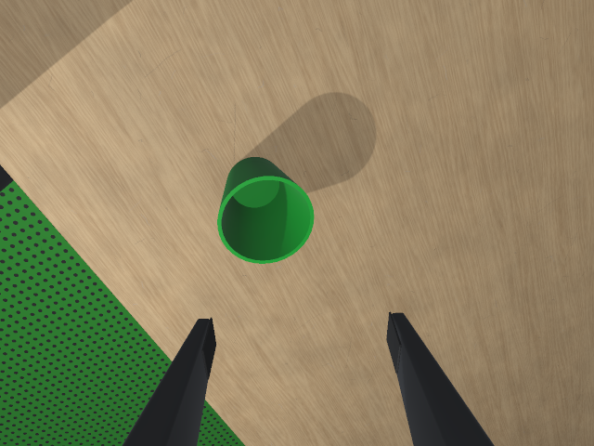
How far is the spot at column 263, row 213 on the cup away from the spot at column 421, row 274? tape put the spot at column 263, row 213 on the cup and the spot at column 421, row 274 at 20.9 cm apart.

20.9 cm

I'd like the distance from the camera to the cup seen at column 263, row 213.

Approximately 37.3 cm

